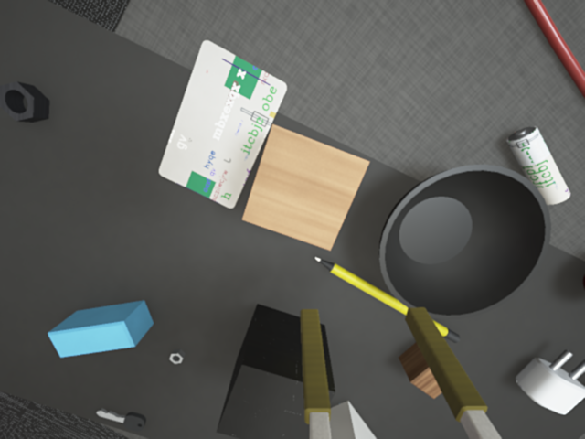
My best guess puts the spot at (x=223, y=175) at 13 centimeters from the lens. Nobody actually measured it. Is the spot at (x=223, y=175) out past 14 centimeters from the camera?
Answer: Yes.
